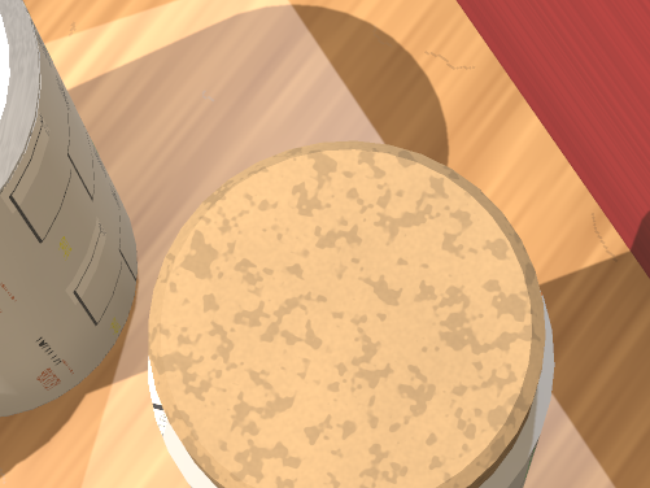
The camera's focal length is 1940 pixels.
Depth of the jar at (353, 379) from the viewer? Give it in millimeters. It's 269 millimeters away.
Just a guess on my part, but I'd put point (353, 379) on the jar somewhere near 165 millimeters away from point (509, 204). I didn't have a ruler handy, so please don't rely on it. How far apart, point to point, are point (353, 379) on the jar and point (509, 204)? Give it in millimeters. Roughly 171 millimeters.
